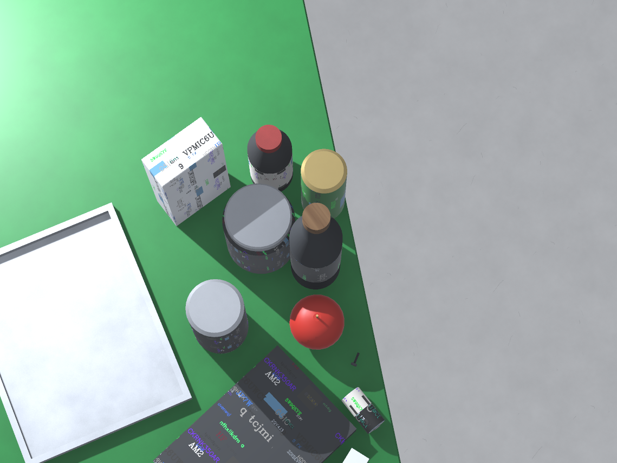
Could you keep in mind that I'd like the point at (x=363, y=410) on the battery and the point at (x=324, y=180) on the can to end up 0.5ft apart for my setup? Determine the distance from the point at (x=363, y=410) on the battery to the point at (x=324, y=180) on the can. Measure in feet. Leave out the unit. 0.9
